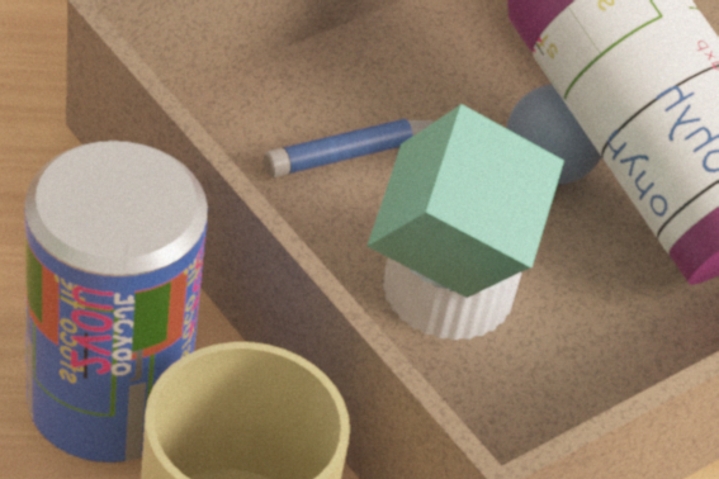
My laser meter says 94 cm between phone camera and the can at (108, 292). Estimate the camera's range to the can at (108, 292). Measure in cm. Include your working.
Depth = 94.0 cm (as stated)
Answer: 94.0 cm
